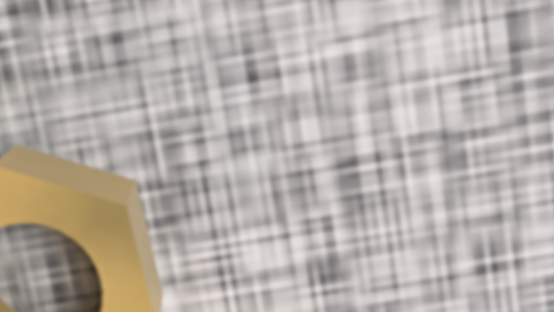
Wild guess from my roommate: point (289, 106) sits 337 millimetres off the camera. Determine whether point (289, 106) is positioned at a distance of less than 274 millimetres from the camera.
yes
